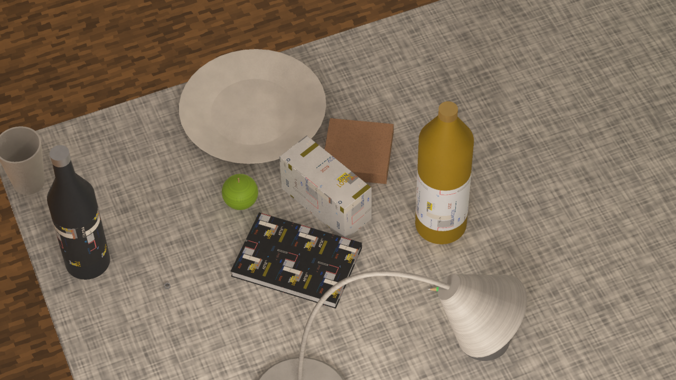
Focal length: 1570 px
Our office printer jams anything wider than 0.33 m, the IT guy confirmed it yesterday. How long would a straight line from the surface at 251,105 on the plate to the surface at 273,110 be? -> roughly 0.04 m
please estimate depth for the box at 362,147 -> I'd say 2.75 m.
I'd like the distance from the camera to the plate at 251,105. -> Roughly 2.84 m from the viewpoint.
